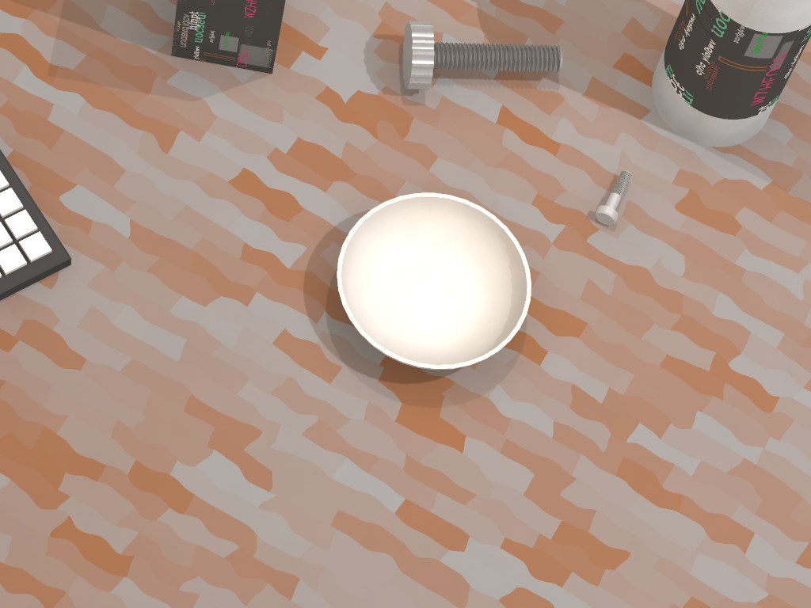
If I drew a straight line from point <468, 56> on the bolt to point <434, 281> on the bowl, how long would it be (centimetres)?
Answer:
17
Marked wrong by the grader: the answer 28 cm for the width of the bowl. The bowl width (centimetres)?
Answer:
13
